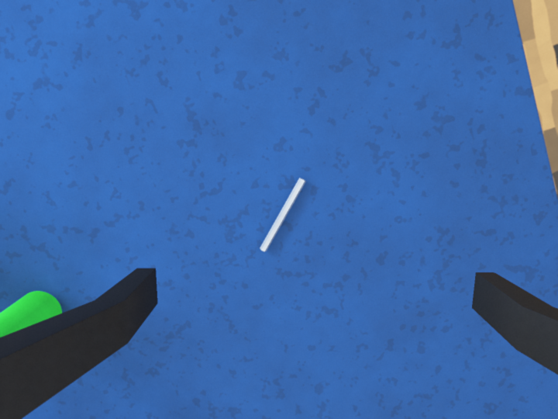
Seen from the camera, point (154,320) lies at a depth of 319 millimetres.
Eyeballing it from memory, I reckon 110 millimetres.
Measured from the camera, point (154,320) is 319 millimetres away.
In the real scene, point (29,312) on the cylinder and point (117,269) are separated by 65 millimetres, point to point.
